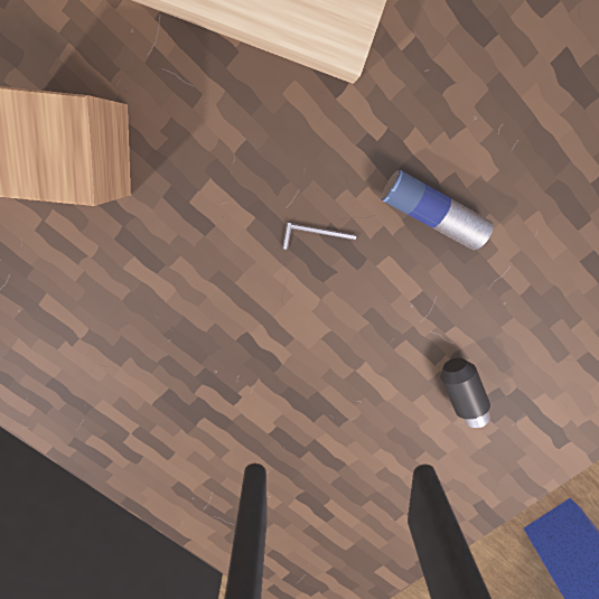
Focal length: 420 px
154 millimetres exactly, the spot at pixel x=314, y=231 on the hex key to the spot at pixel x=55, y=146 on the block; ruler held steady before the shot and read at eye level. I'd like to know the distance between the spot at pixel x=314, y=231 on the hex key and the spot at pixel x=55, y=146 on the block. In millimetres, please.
154 millimetres.
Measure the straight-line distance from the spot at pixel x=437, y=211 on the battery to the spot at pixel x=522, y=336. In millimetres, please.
Around 125 millimetres.
